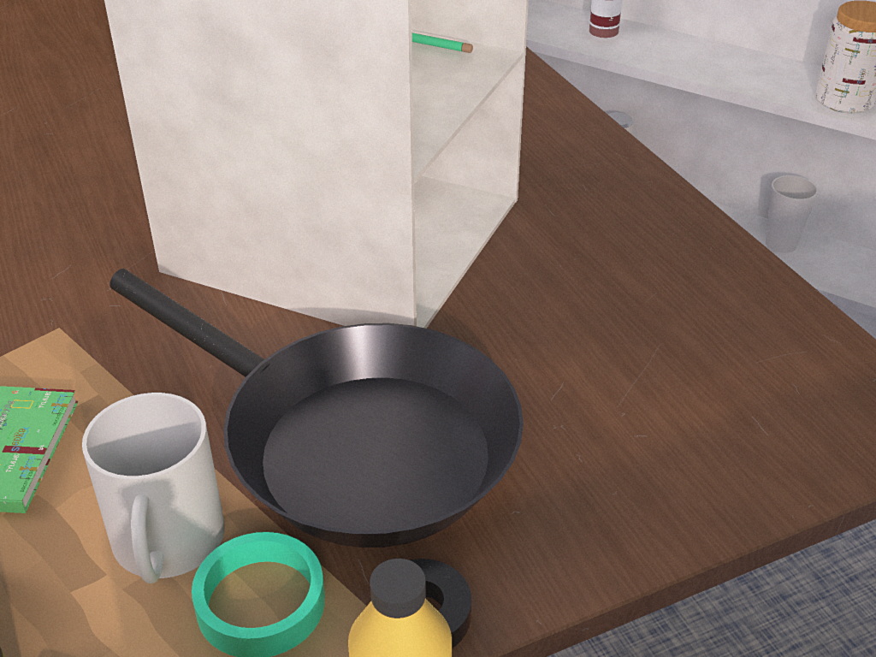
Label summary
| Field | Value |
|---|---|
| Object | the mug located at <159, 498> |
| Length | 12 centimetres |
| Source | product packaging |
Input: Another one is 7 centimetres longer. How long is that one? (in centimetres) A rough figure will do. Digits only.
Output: 19
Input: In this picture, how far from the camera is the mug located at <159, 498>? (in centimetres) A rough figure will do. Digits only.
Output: 67
